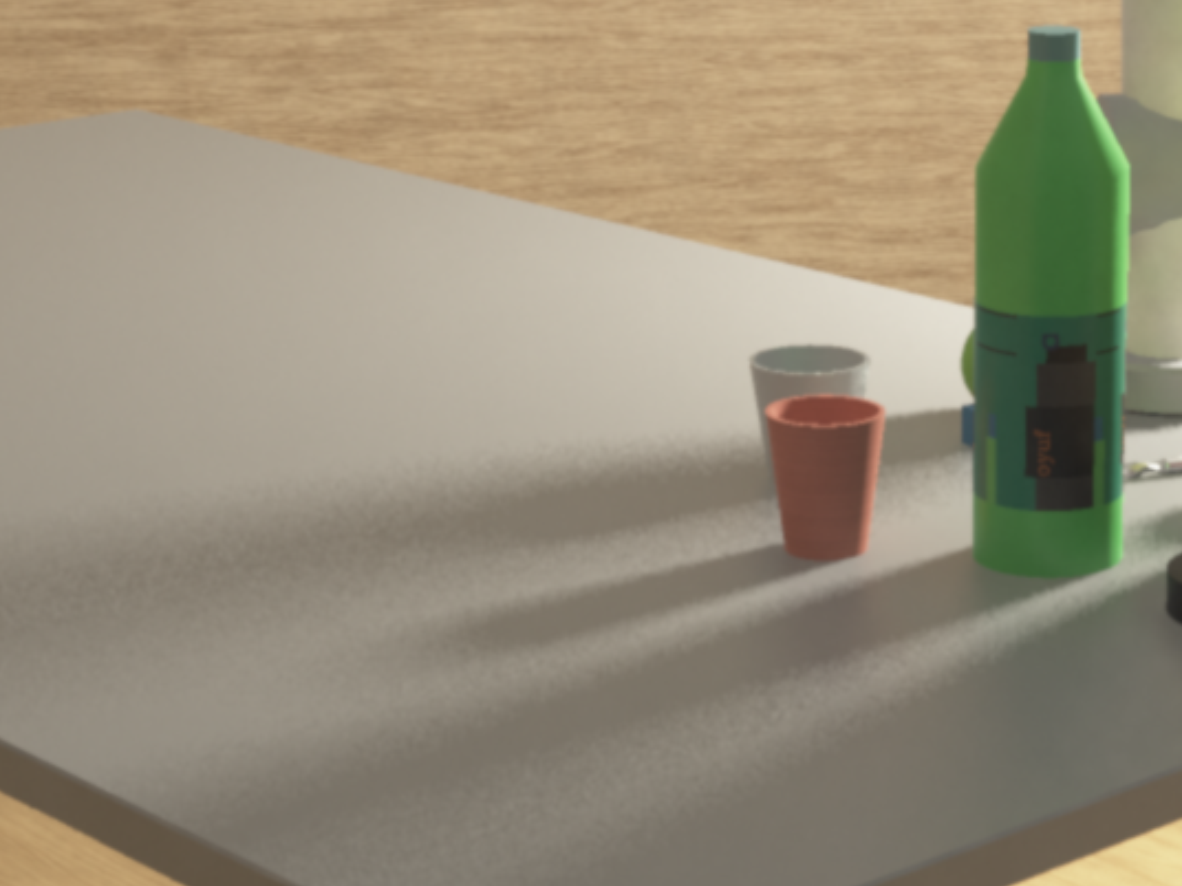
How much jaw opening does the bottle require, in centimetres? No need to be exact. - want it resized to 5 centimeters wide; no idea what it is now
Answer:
approximately 9 centimeters
